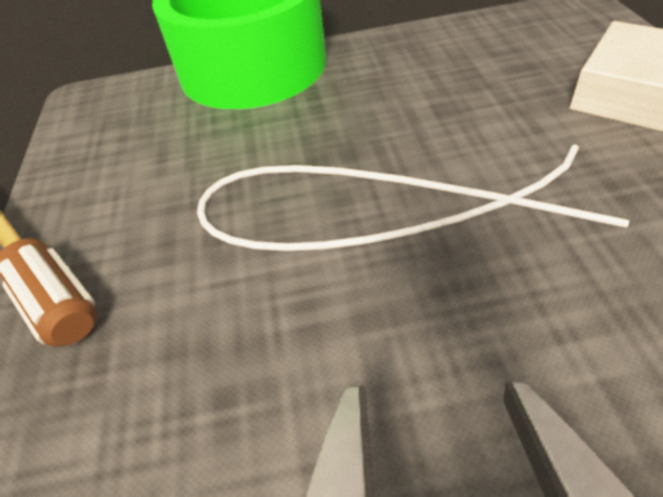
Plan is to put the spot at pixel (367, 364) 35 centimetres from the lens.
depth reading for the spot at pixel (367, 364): 17 centimetres
